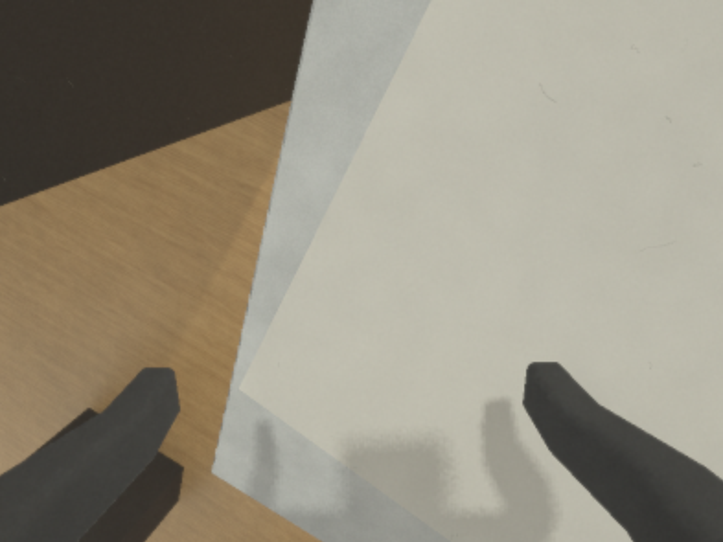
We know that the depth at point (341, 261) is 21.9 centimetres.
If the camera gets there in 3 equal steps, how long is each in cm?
That would be 7.3 centimetres.
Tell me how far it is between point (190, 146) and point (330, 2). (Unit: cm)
Straight-line distance, point (190, 146) to point (330, 2): 117 centimetres.
